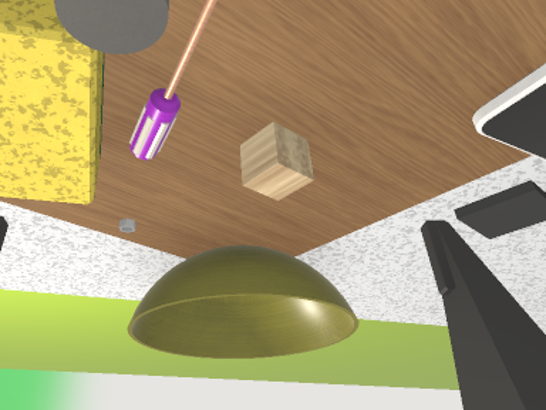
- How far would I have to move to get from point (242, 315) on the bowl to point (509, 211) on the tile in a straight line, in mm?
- Roughly 219 mm
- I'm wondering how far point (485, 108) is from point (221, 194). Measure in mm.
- Roughly 142 mm
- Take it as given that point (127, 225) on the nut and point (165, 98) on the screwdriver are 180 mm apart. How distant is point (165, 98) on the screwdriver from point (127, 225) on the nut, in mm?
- 180 mm
